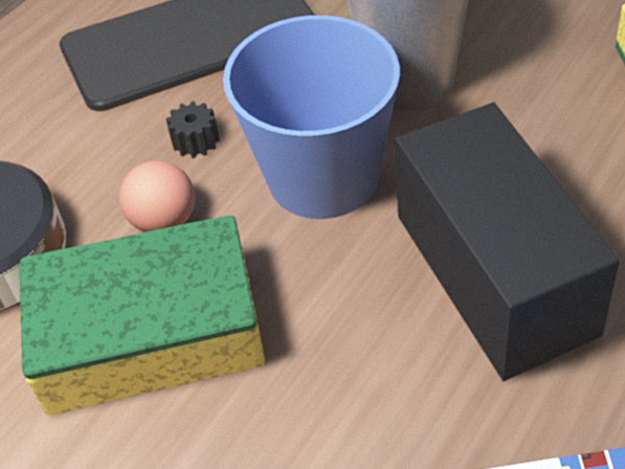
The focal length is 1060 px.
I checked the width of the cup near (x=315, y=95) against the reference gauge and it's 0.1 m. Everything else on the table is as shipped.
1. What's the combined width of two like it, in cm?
That would be 20 centimeters.
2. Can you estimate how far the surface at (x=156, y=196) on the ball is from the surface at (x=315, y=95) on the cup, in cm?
It comes to 13.1 centimeters.
